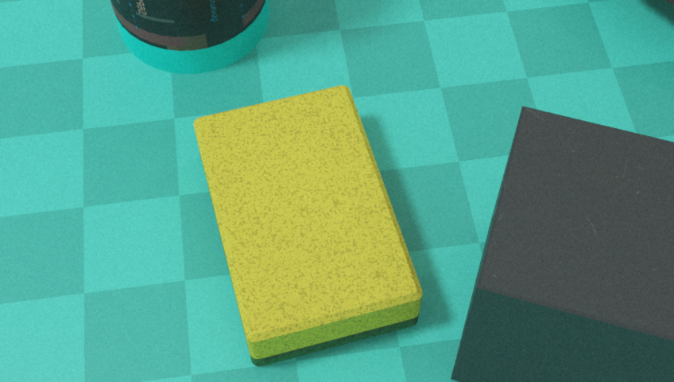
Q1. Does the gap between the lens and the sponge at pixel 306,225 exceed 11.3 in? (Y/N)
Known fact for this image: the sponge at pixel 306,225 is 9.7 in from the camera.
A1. N.

